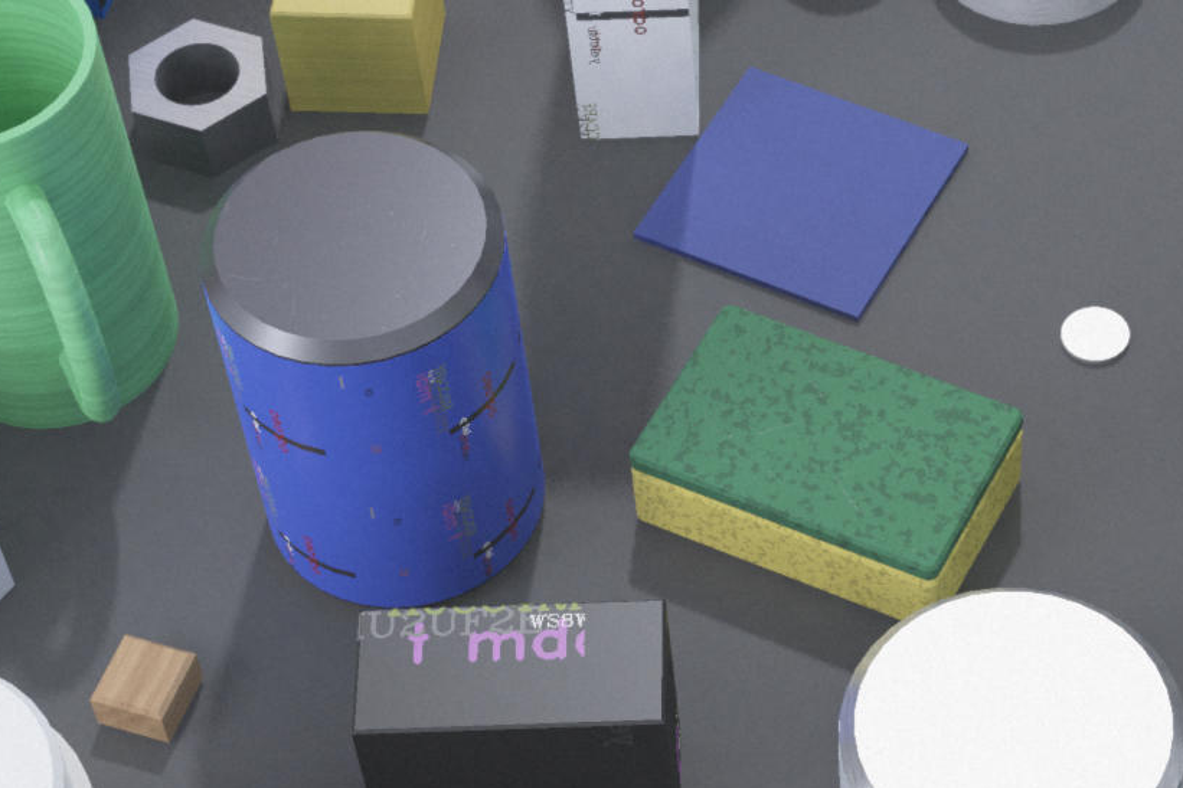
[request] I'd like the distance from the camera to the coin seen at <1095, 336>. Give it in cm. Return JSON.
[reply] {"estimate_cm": 91.5}
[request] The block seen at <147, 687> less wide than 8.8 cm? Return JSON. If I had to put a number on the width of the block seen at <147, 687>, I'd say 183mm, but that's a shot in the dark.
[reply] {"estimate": true}
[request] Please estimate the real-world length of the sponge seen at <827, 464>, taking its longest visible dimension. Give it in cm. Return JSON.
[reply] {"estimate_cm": 9.2}
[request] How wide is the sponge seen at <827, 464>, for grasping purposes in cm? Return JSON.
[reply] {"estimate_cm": 6.3}
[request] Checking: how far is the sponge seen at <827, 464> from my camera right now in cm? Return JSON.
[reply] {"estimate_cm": 86}
